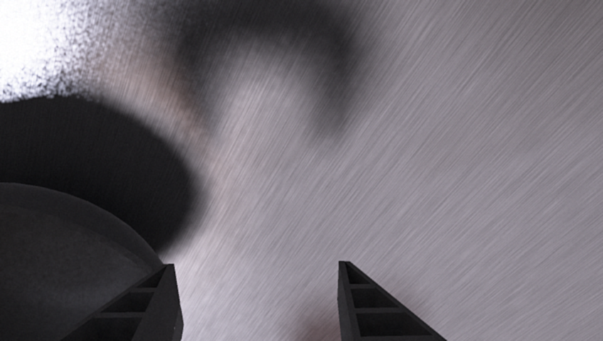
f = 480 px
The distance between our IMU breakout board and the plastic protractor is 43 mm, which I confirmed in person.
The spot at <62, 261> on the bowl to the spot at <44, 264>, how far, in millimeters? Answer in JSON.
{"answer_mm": 8}
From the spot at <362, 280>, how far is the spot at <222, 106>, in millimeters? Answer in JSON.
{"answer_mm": 67}
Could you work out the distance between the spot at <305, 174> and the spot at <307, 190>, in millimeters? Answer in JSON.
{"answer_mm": 8}
